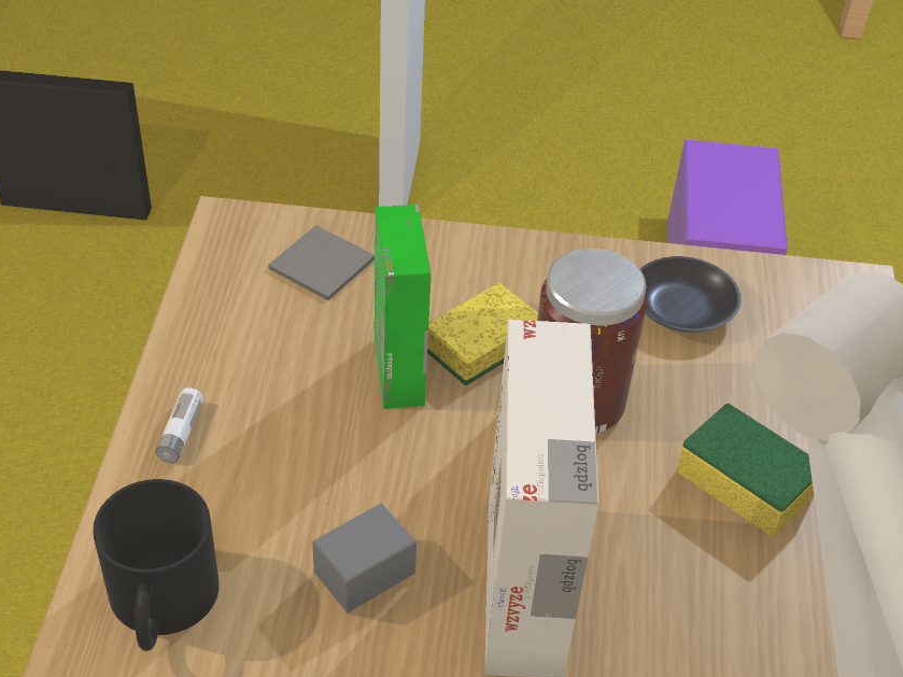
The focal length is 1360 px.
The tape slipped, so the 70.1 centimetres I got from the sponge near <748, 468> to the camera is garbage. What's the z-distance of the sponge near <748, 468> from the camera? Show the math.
Physical size ≈ 10.6 cm
Endpoints: (695, 430), (804, 505)
Apparent size = √((804 - 695)² + (505 - 430)²) = 132 px
Distance = focal length · physical size / apparent size = 1360 · 10.6 / 132 = 109.2 cm
